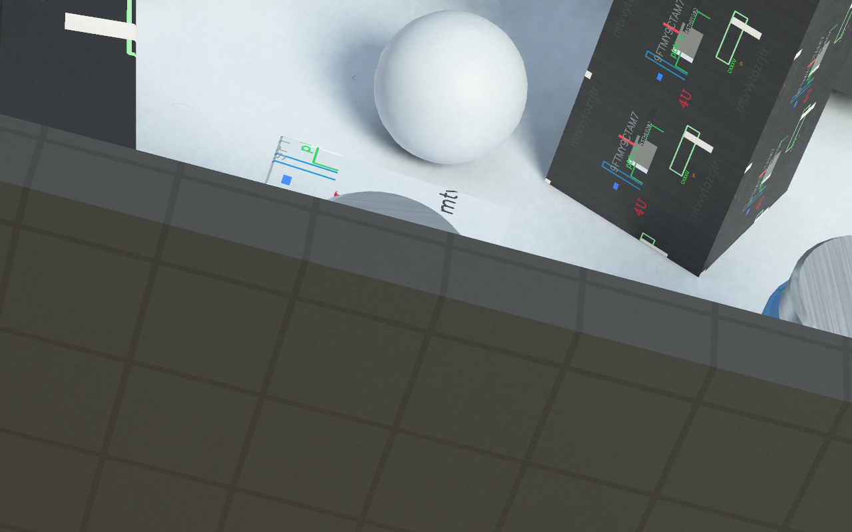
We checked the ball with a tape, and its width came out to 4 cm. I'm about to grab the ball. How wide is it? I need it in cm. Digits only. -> 4
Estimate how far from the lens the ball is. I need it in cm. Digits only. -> 76.8
